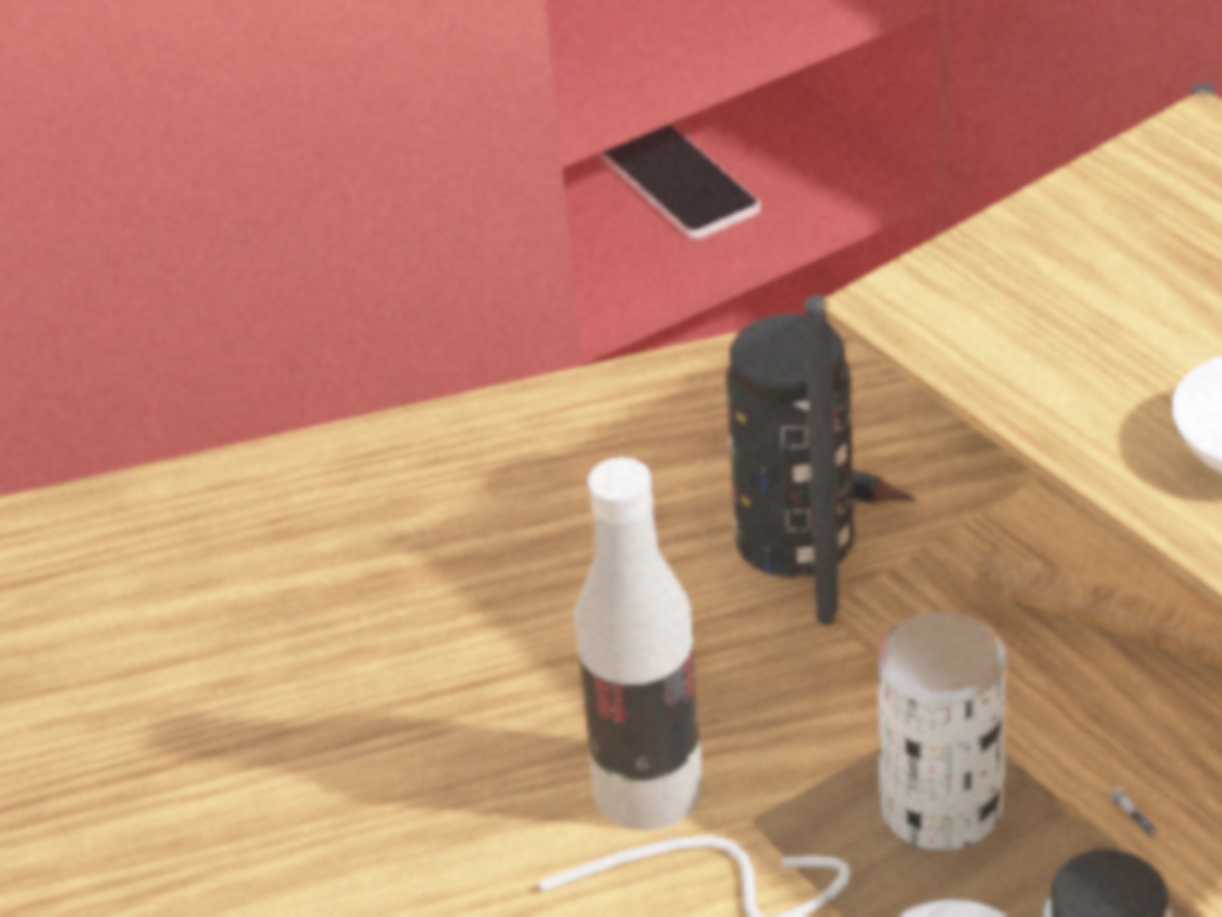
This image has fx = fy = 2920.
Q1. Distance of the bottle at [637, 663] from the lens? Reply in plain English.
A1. Approximately 1.5 m.

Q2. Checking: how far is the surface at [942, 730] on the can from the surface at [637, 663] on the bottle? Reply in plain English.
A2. Somewhere around 0.16 m.

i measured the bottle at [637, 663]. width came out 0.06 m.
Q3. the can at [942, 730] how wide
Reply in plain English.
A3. 0.07 m wide.

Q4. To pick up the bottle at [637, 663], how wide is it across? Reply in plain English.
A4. It's 0.06 m.

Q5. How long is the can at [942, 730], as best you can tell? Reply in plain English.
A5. 0.14 m end to end.

